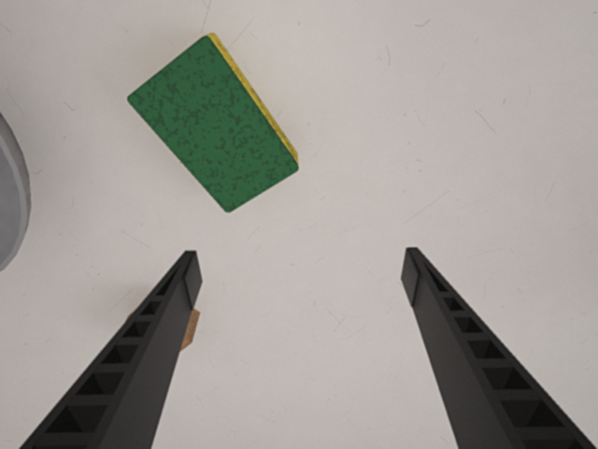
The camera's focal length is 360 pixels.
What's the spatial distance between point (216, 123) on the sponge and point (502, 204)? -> Around 208 millimetres.
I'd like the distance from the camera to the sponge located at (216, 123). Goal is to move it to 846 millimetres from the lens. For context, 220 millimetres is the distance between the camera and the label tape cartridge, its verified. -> That's 202 millimetres.
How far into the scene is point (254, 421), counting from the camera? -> Its depth is about 404 millimetres.
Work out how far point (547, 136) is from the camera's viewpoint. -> Looks like 238 millimetres.
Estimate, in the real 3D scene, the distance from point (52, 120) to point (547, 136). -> They're about 314 millimetres apart.
